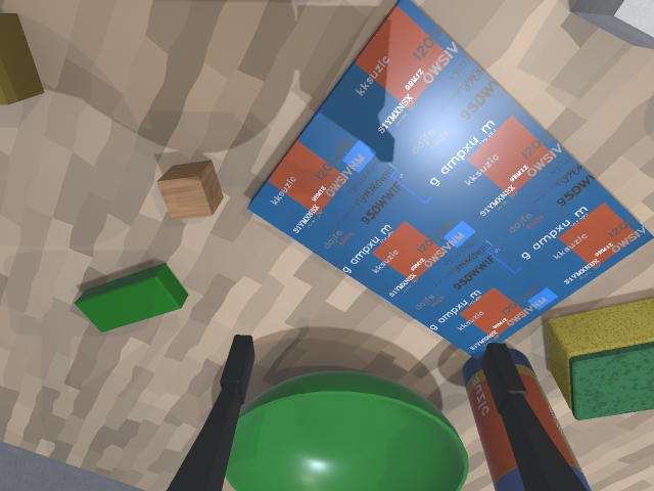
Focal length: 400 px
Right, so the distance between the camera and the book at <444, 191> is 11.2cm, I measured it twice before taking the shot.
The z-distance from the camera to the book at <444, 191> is 11.2cm.
